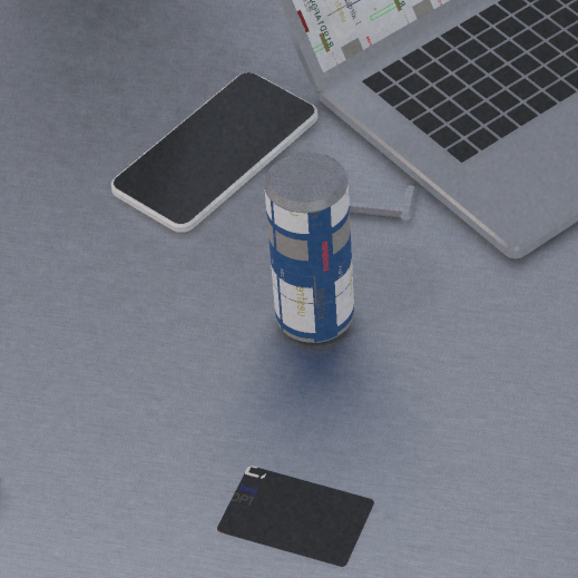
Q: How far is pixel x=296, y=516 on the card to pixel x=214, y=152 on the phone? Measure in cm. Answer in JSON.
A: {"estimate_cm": 32}
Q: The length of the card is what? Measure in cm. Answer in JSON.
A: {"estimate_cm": 9}
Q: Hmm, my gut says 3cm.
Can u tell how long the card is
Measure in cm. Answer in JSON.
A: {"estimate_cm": 9}
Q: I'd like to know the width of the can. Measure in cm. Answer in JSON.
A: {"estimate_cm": 5}
